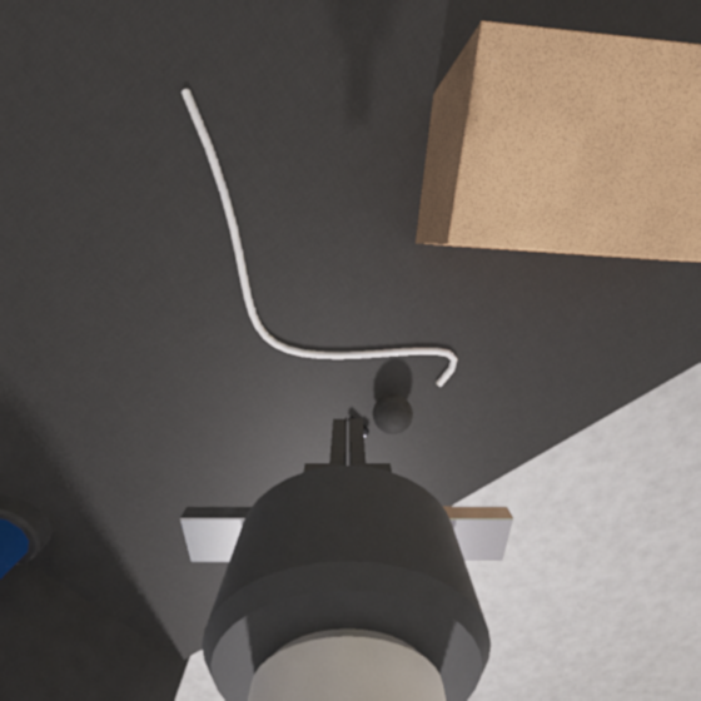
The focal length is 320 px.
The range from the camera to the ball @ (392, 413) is 319 mm.
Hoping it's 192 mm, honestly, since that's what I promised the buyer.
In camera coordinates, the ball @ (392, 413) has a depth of 319 mm.
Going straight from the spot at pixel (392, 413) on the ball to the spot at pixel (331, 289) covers 138 mm.
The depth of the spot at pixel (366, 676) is 65 mm.
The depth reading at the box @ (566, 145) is 199 mm.
